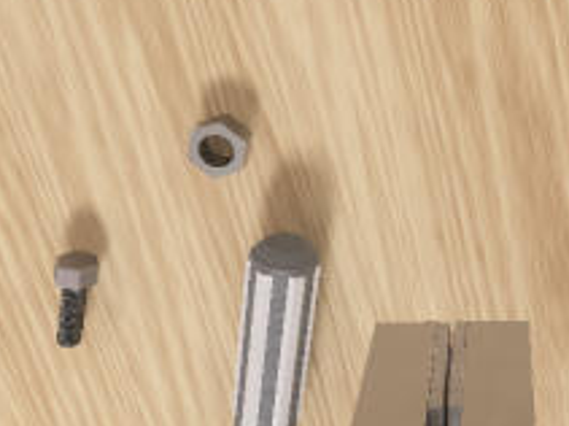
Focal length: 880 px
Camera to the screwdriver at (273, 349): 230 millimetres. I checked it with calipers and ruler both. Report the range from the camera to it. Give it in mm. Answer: 230
